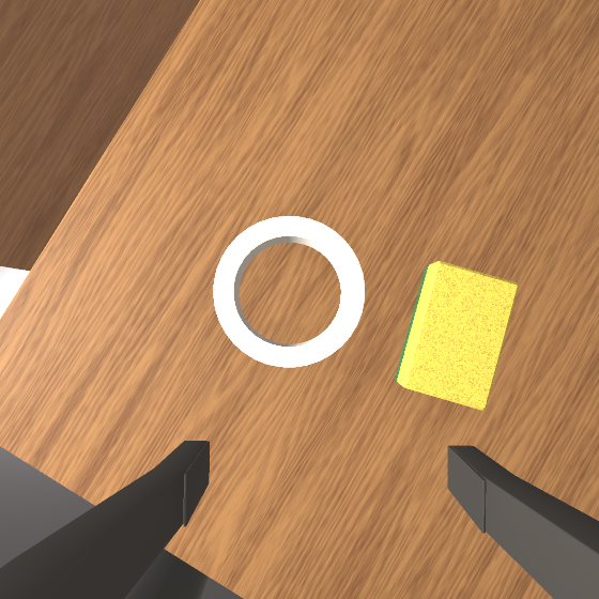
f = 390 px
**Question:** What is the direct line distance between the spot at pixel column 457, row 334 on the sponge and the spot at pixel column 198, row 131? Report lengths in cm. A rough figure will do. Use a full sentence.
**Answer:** The Euclidean distance from the spot at pixel column 457, row 334 on the sponge to the spot at pixel column 198, row 131 measures 24cm.

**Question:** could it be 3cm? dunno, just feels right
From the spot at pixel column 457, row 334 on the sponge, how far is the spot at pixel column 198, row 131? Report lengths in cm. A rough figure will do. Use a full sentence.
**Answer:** The direct distance between the spot at pixel column 457, row 334 on the sponge and the spot at pixel column 198, row 131 works out to 24cm.

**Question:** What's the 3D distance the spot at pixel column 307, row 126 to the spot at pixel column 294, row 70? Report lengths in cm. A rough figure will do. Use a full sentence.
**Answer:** The vector from the spot at pixel column 307, row 126 to the spot at pixel column 294, row 70 has a length of 5cm.

